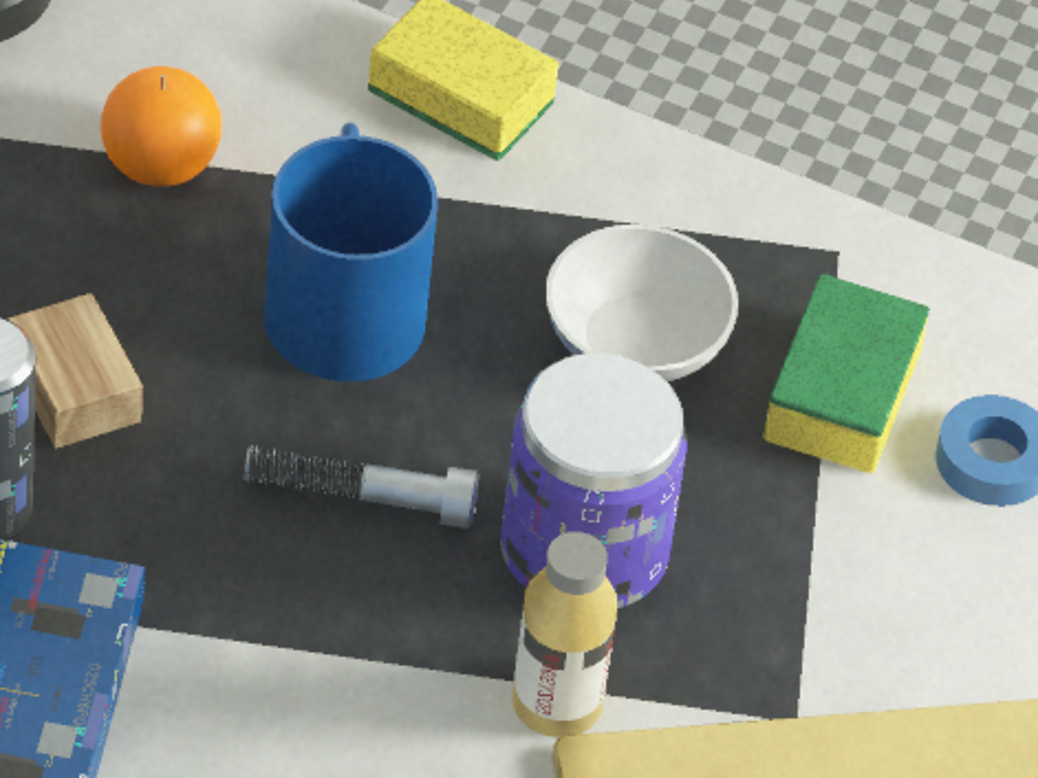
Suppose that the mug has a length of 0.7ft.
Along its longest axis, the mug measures 0.7ft.
